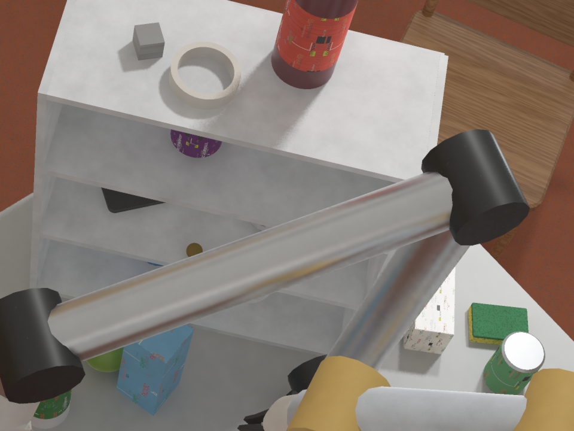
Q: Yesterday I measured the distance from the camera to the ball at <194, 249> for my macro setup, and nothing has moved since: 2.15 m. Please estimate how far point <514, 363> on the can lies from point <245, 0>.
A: About 1.84 m.
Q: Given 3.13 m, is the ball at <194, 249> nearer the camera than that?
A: Yep.
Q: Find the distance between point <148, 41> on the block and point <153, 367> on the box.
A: About 0.52 m.
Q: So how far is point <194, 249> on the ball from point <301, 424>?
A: About 0.62 m.
